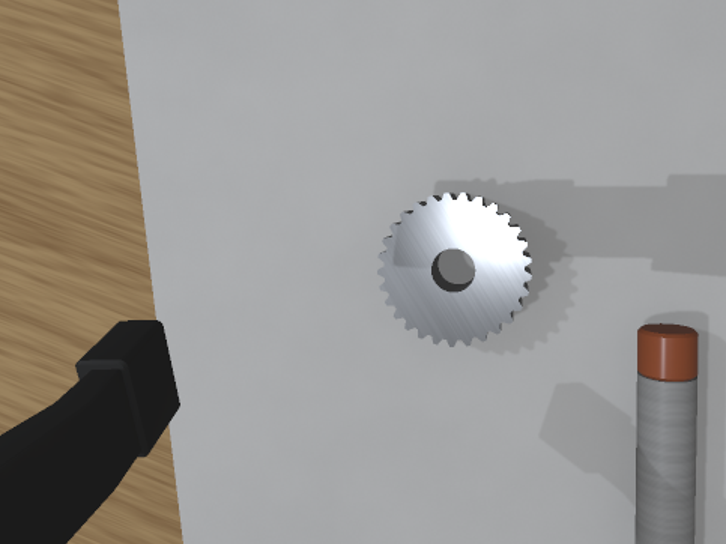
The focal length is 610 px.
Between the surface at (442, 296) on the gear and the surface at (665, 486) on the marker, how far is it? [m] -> 0.09 m.
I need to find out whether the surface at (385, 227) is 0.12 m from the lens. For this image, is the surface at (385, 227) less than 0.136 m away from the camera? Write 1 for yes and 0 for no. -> 0
